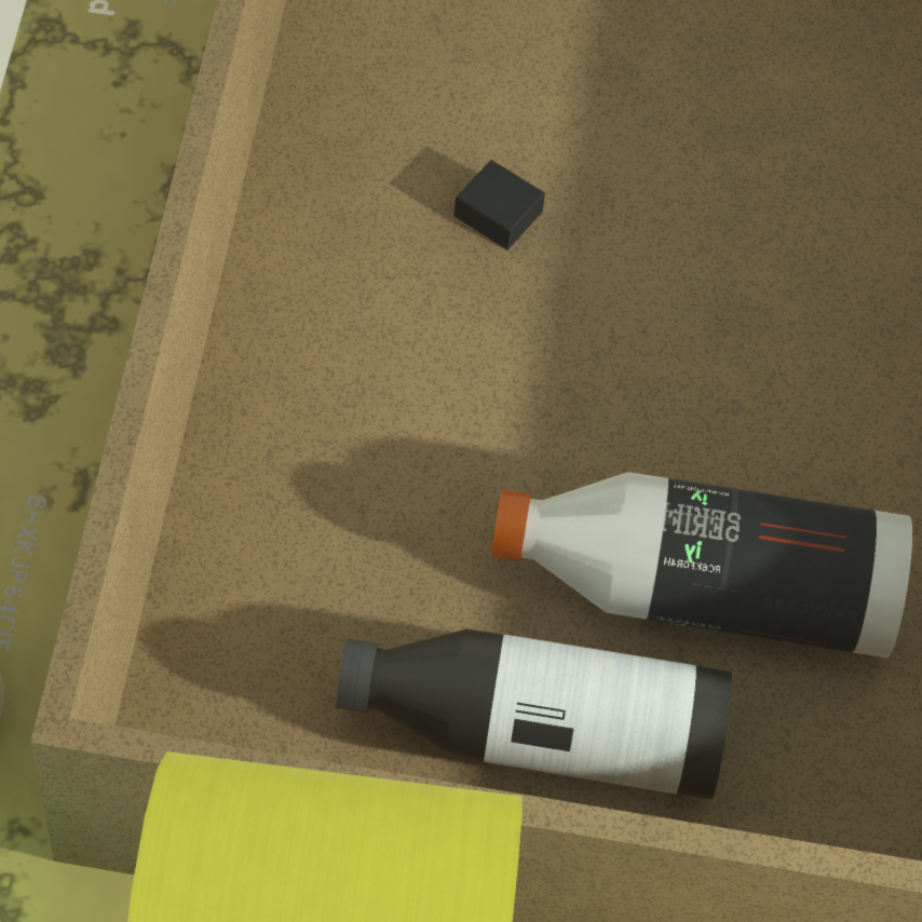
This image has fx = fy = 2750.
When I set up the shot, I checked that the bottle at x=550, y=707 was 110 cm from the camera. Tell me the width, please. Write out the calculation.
Depth ≈ 110.0 cm (given)
Opposite edges: (522, 768), (543, 641)
Span in the image = √((543 − 522)² + (768 − 641)²) = 129 px
True span = depth × span in the image / focal length = 110.0 × 129 / 2750 = 5.2 cm
